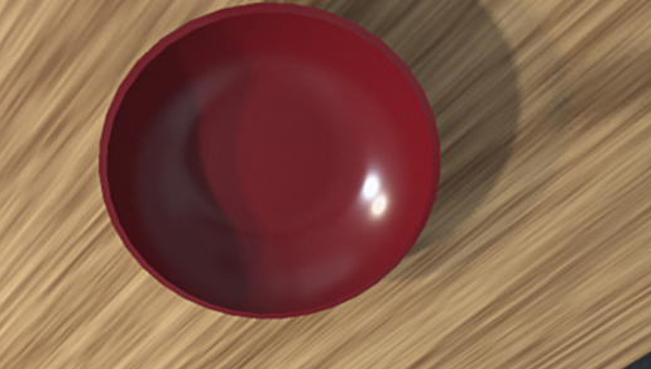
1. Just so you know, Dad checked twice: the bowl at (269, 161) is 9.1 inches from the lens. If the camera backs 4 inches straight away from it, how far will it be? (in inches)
13.1 inches.
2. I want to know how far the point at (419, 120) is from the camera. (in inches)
8.2 inches.
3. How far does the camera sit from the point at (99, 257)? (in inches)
9.7 inches.
